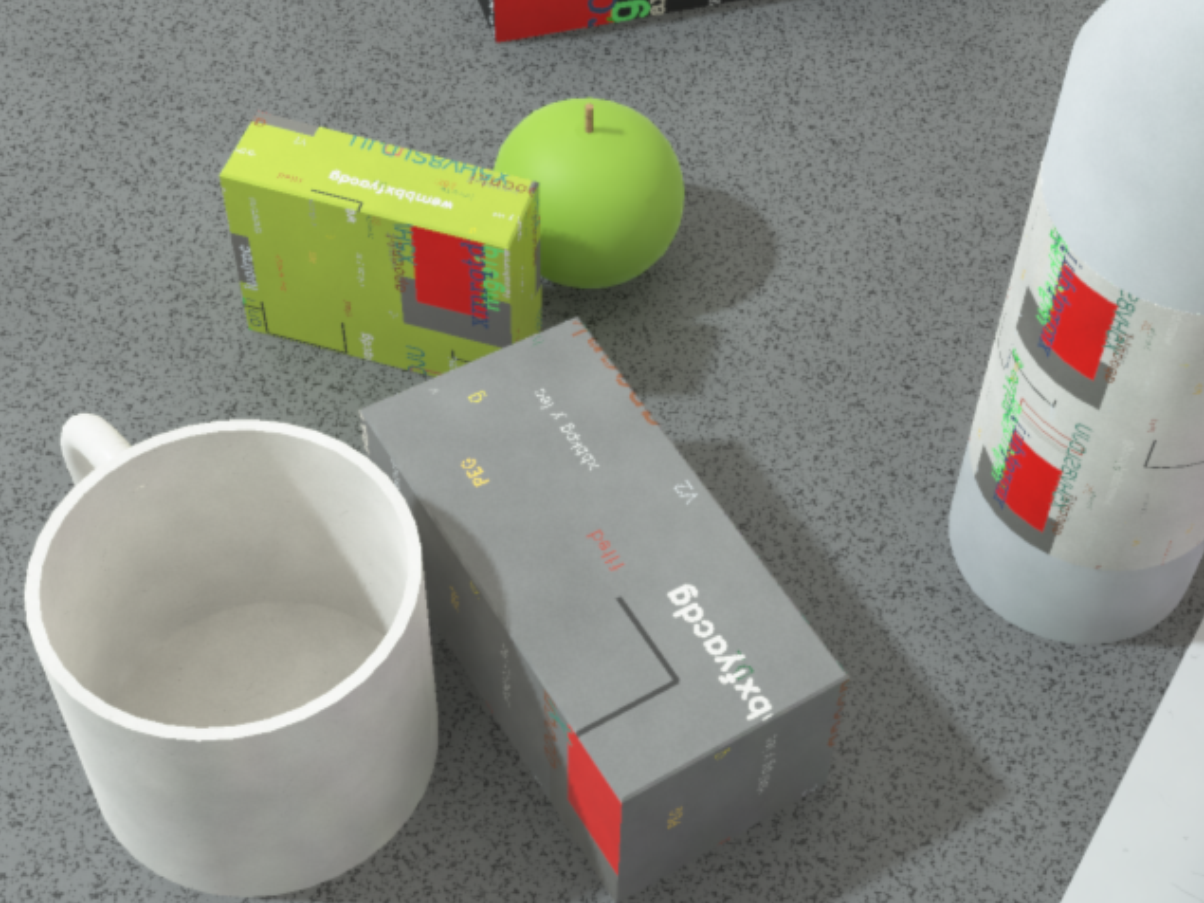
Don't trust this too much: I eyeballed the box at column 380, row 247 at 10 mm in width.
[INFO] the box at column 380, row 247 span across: 91 mm
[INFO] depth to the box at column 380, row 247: 578 mm
